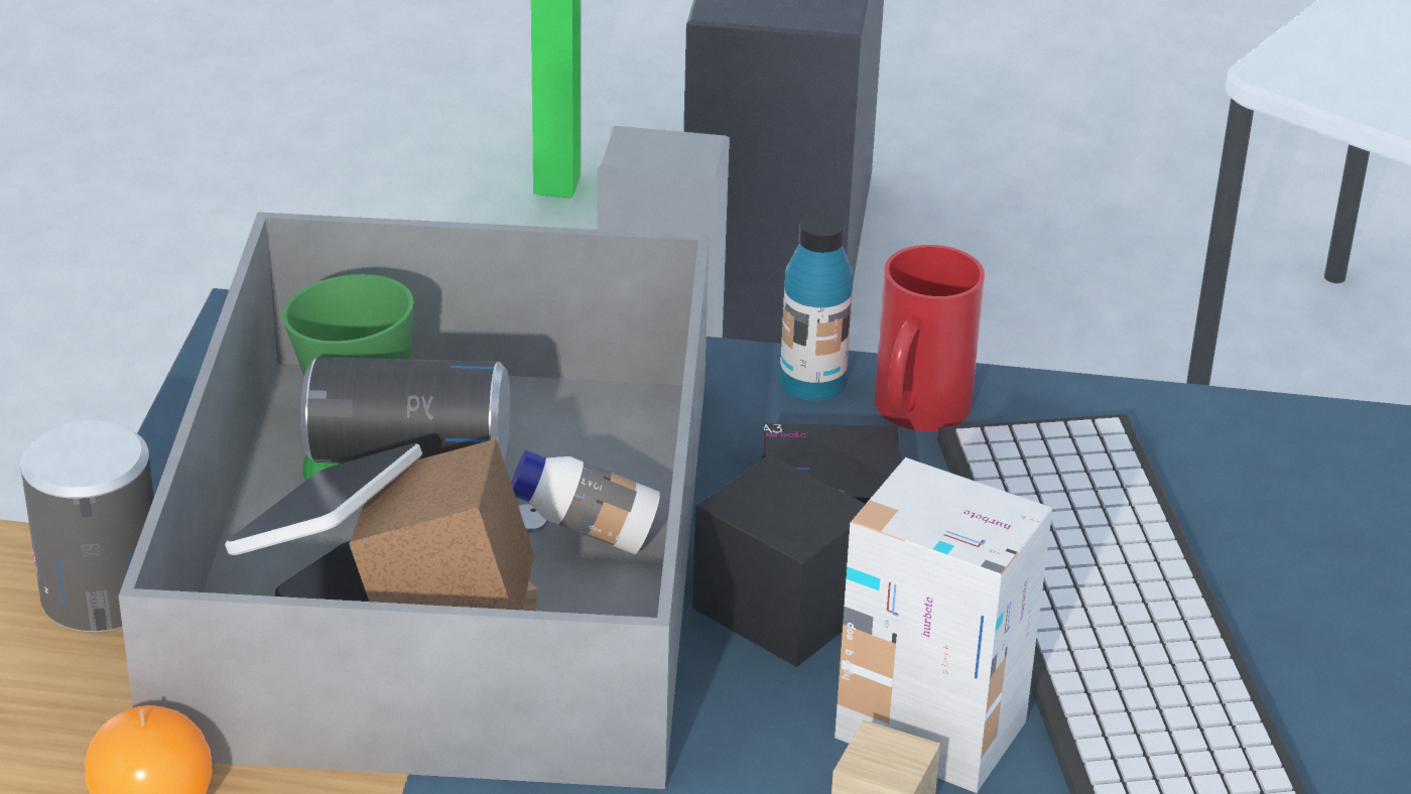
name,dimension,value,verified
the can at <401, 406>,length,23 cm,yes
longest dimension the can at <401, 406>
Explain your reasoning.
True size ≈ 23.0 cm (given)
No estimate is needed, so the answer is 23.0 cm.
